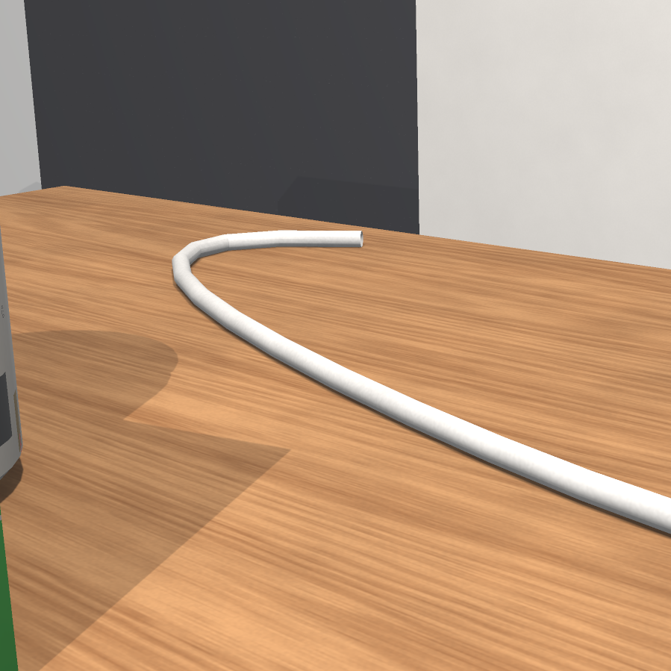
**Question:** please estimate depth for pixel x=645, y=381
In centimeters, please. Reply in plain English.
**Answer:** Close to 28 cm.

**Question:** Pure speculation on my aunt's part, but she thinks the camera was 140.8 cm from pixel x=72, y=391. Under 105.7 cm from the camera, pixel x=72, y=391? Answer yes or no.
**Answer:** Yes

